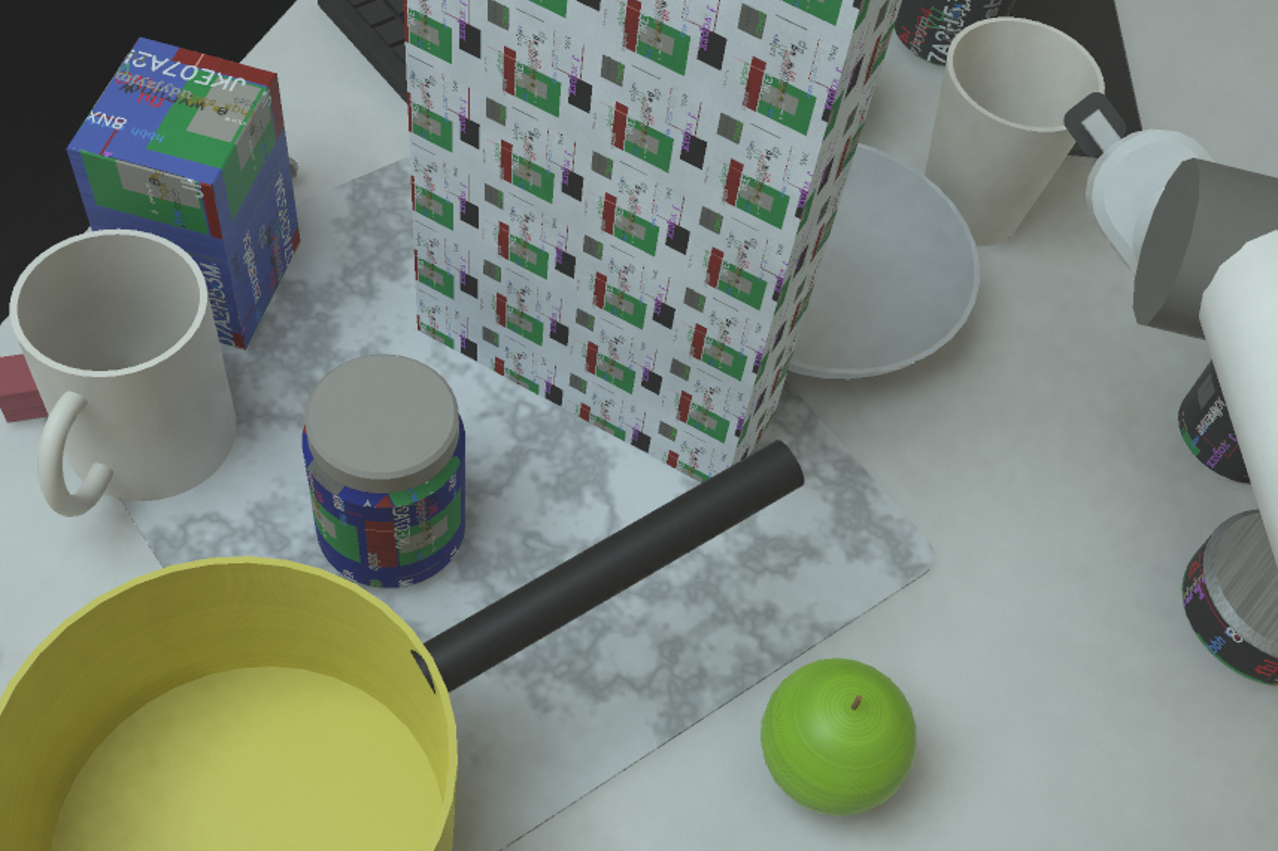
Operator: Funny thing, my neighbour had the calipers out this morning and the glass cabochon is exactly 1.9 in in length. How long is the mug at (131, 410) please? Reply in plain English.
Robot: Roughly 4.9 in.
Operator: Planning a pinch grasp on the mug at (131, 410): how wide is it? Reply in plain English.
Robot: I'd put it at 3 in.
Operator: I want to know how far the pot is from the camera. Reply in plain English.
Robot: I'd estimate 25.2 in.
